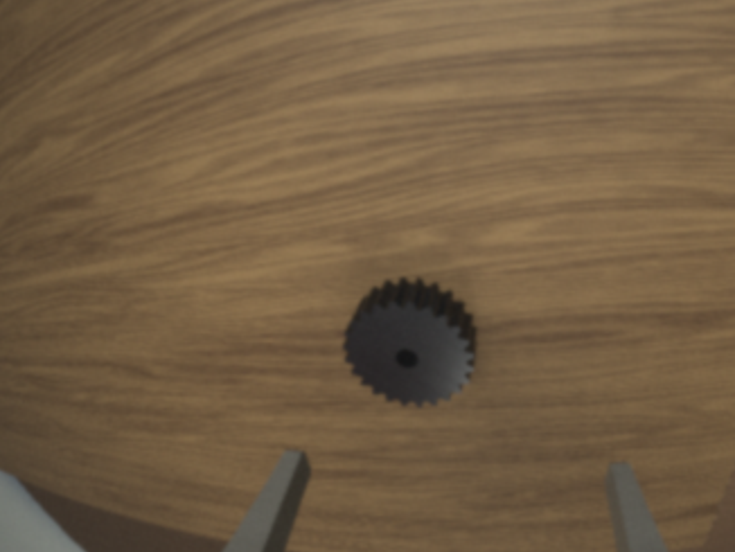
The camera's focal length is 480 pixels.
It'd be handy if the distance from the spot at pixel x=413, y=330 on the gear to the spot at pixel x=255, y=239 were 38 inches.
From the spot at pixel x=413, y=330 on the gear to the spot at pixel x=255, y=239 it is 3 inches.
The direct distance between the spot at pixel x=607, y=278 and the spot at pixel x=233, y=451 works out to 10 inches.
